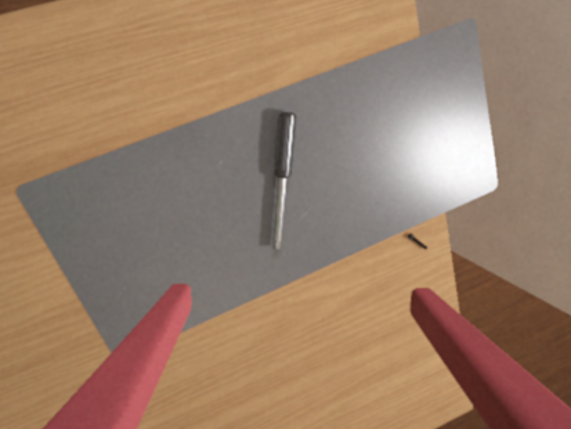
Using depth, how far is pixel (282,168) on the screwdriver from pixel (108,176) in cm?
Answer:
18 centimeters
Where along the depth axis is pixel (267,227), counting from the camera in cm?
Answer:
47.1 centimeters
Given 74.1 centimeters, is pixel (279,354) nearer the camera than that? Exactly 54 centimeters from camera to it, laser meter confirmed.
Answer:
yep
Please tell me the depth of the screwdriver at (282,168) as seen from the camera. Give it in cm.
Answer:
44.4 centimeters
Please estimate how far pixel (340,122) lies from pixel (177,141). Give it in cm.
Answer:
18.8 centimeters
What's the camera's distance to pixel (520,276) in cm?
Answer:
92.8 centimeters
